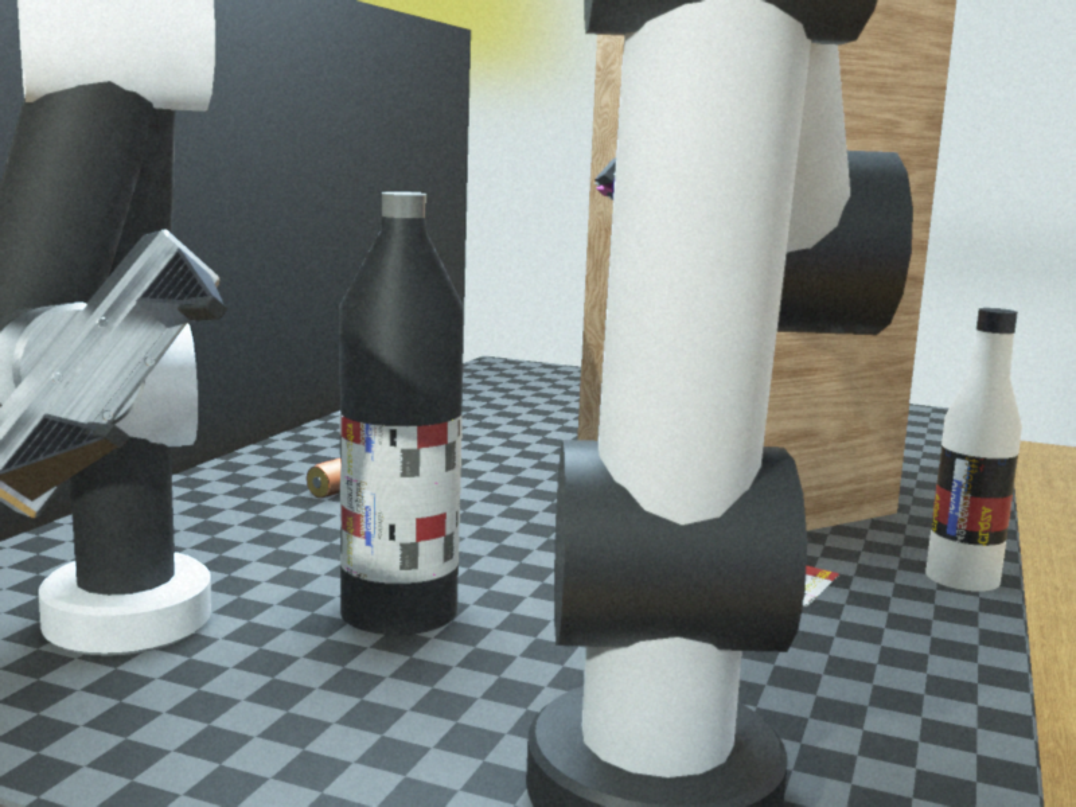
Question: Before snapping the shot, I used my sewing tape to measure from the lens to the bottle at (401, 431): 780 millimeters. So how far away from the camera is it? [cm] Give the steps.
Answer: Distance from the camera = 78.0 cm, as given
Answer: 78.0 cm
